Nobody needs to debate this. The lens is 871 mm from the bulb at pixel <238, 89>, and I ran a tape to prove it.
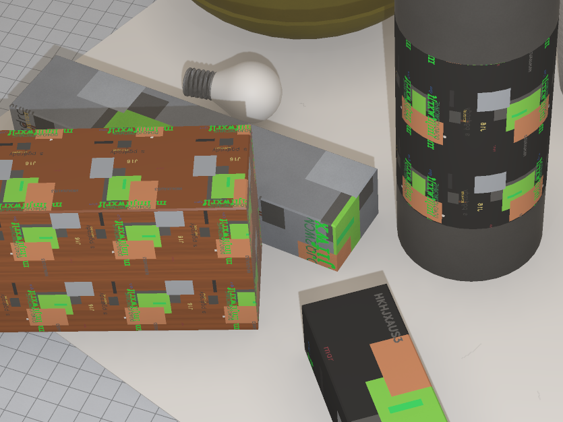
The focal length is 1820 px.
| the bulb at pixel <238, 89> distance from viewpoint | 871 mm. |
